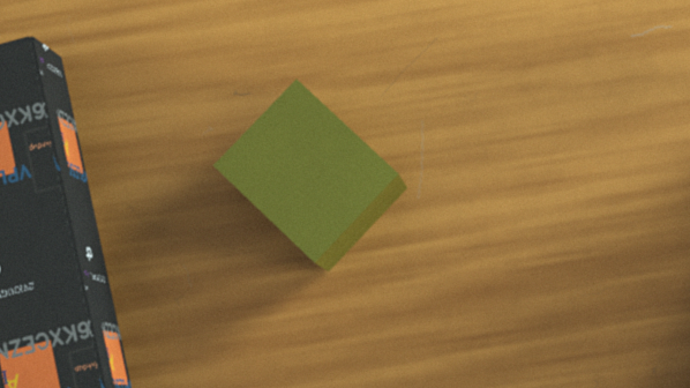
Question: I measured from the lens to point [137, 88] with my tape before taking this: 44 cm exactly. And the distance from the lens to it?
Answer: 44 cm

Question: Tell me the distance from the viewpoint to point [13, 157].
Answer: about 41.4 cm

